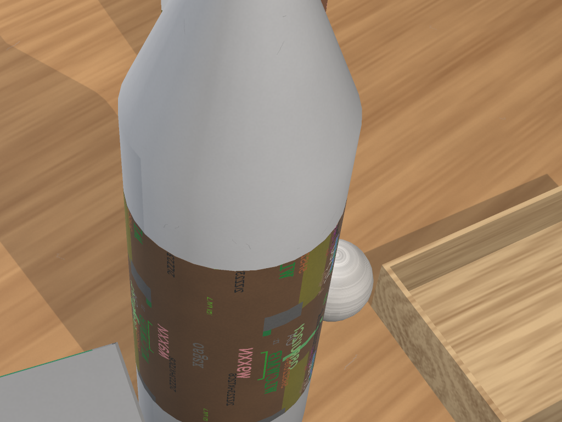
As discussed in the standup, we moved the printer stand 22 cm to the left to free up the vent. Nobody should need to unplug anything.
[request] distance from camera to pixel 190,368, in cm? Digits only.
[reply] 36.2
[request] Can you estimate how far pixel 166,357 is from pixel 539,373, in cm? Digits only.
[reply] 19.6
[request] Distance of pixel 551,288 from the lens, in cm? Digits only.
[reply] 50
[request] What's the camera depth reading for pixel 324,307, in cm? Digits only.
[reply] 37.2
